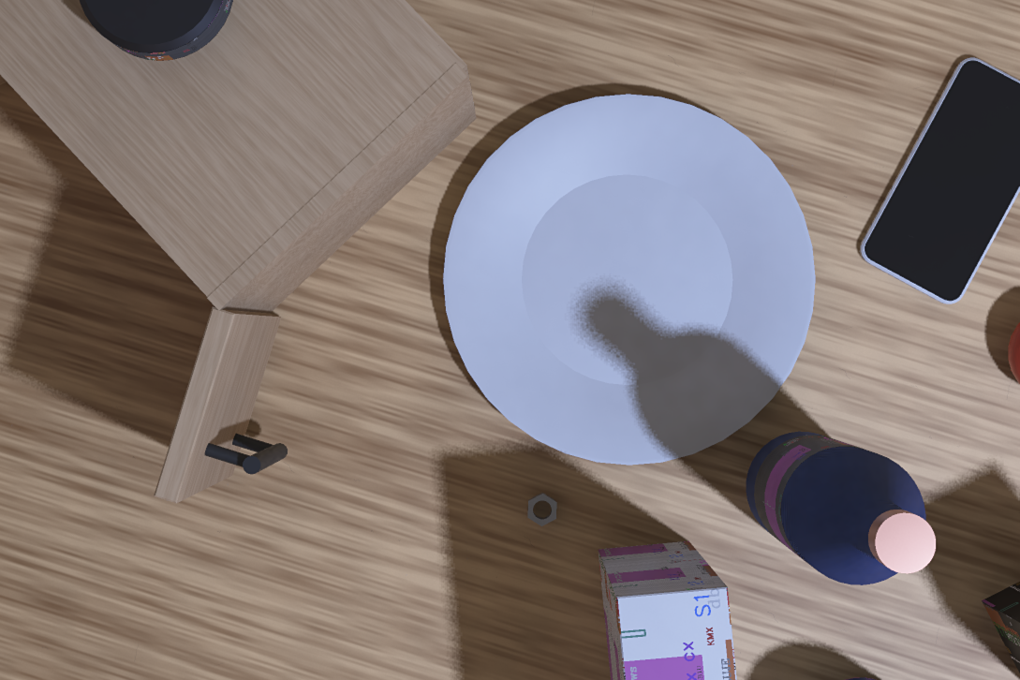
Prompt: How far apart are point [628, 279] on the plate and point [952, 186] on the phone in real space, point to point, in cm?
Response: 22.7 cm.

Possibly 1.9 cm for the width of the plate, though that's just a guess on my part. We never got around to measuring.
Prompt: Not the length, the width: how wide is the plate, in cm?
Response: 24.8 cm.

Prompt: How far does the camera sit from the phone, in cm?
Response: 112.9 cm.

